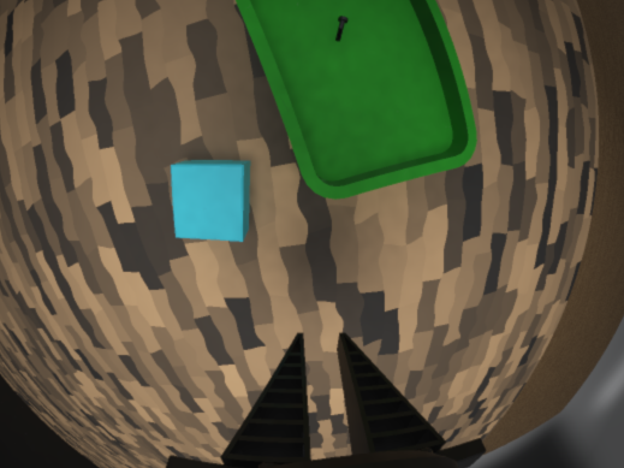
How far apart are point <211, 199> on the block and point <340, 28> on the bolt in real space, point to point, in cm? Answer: Straight line: 12.1 cm.
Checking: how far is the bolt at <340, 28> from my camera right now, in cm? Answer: Around 11.7 cm.
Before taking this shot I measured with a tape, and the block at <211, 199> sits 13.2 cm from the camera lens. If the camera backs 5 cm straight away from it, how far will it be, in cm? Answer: That comes to 18.2 cm.
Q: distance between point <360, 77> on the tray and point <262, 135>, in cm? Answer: It comes to 6.6 cm.
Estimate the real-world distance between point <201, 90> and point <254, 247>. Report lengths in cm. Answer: I get 10.4 cm.
